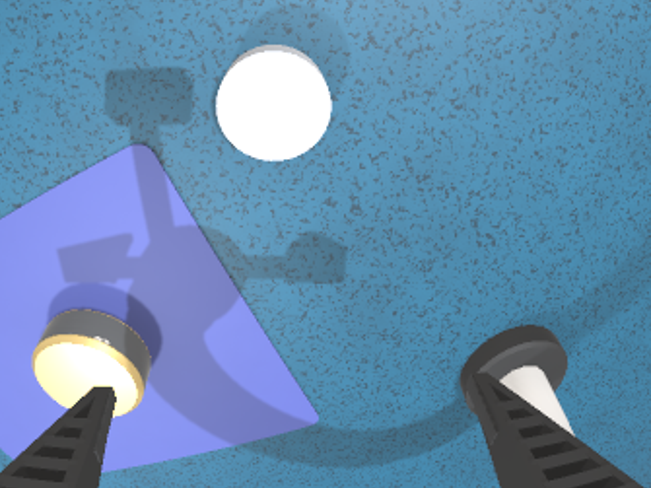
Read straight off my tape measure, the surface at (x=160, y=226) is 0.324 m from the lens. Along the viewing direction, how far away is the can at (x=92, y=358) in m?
0.332
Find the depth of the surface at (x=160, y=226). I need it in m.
0.324
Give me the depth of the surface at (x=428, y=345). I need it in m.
0.406
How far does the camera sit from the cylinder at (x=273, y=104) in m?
0.261
